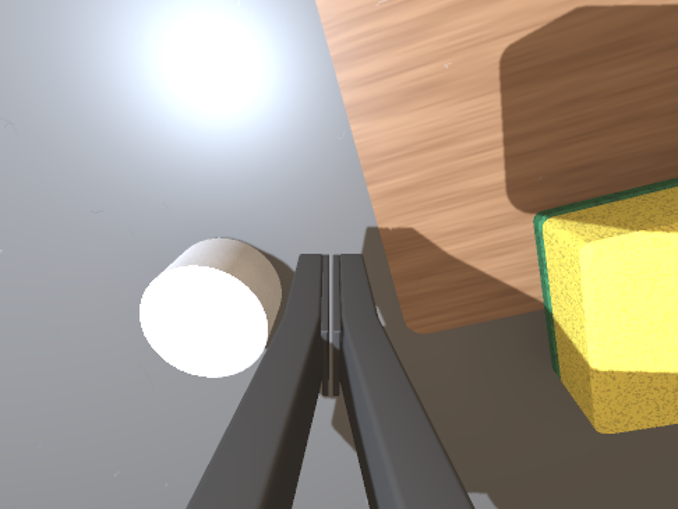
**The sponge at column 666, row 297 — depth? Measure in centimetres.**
10.6cm

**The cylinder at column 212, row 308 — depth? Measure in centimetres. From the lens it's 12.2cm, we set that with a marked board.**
12.2cm

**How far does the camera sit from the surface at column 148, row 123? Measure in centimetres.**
12.4cm

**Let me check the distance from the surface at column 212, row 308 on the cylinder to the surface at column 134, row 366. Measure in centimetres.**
7.2cm

